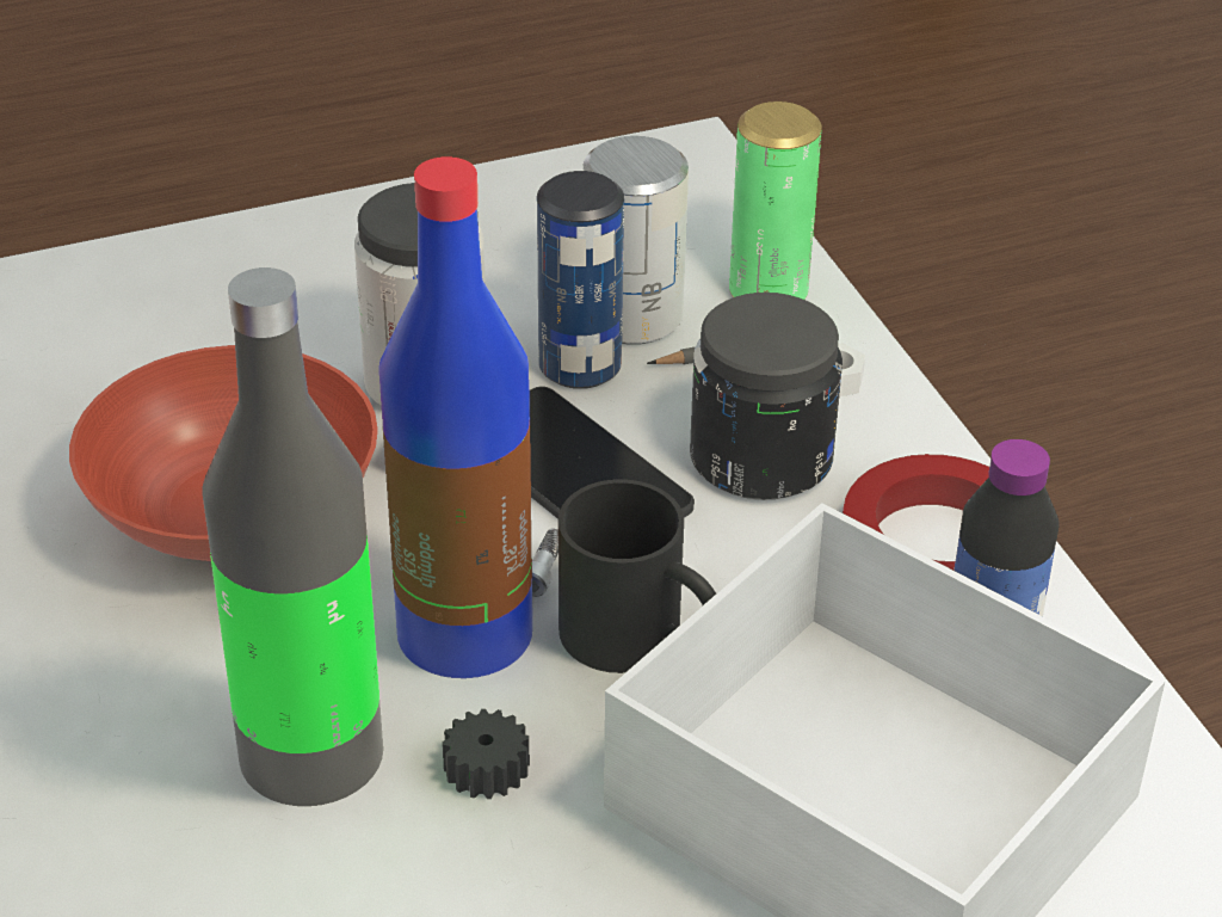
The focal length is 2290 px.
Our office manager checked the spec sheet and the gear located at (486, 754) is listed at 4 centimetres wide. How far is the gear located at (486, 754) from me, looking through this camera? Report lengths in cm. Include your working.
True span = 4.0 cm (from the question)
Opposite edges: (443, 754), (529, 754)
Span in pixels = 529 - 443 = 86 px
Depth = focal length * true span / span in pixels = 2290 * 4.0 / 86 = 106.5 cm
